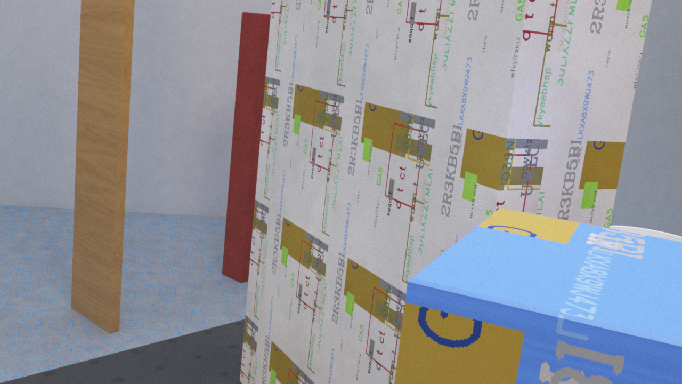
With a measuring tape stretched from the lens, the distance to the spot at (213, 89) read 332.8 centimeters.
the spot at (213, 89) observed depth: 332.8 centimeters
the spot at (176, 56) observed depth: 326.7 centimeters
